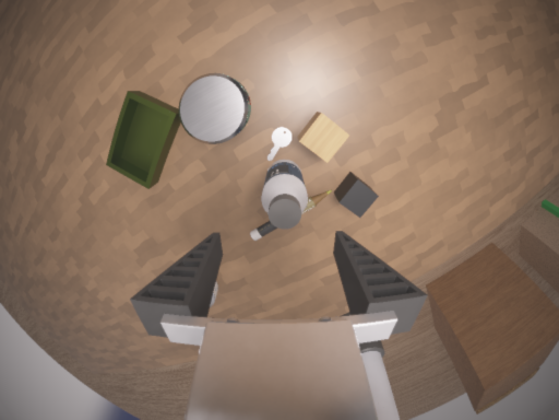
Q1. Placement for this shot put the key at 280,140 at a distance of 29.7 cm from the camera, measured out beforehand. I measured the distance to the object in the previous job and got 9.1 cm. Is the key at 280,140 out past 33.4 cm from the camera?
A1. no

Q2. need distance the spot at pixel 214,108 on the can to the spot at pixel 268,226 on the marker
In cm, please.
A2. 16.9

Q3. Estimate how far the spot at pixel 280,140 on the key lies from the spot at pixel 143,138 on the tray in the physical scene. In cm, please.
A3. 18.8

